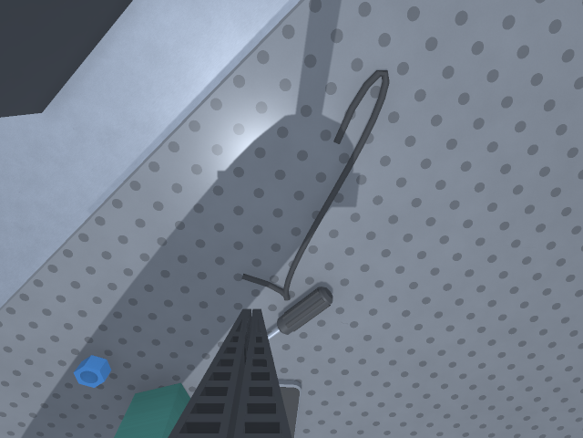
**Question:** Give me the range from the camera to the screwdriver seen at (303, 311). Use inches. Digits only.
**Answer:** 11

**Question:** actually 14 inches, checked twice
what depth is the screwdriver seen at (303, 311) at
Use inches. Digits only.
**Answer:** 14

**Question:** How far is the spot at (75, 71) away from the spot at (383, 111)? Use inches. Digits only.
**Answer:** 43

